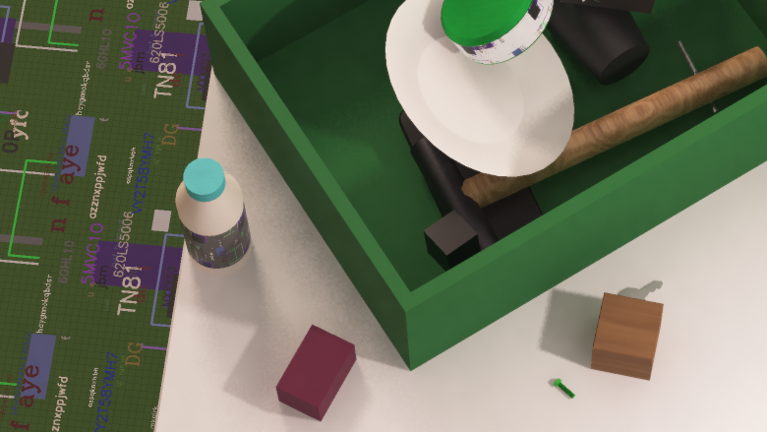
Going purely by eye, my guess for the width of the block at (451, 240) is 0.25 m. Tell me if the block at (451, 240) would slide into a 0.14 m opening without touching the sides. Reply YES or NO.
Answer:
YES
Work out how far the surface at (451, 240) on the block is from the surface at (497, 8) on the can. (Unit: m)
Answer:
0.18 m
